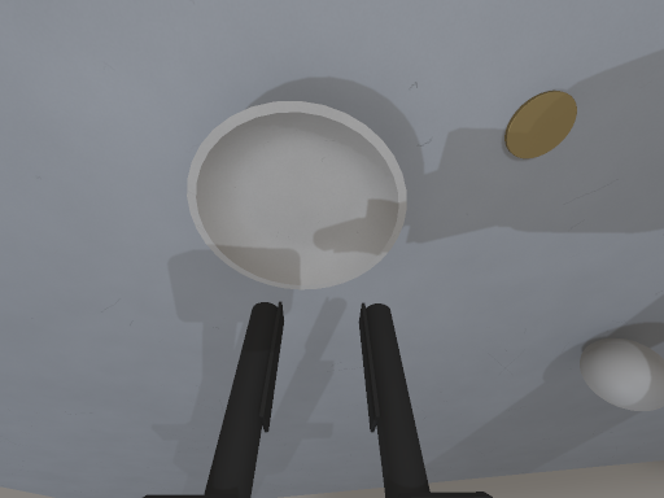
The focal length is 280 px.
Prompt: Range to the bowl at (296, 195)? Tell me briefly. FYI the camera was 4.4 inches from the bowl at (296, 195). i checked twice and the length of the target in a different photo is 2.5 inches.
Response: The bowl at (296, 195) sits 4.4 inches from the camera.

